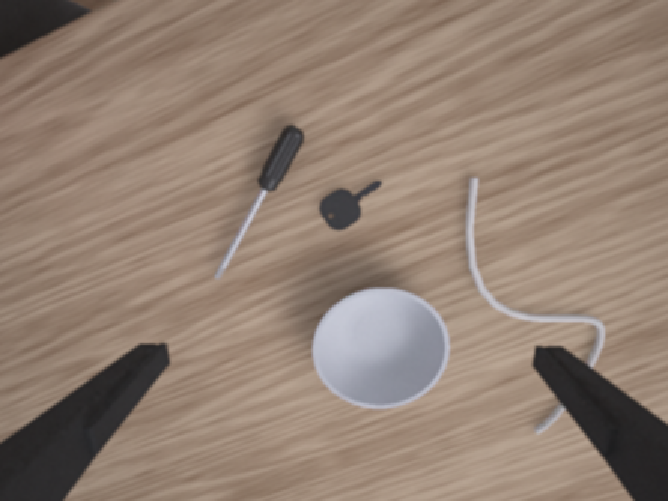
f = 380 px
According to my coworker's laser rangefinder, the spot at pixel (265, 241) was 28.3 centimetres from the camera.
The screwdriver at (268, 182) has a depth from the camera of 25.6 centimetres.
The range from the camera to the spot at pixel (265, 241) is 28.3 centimetres.
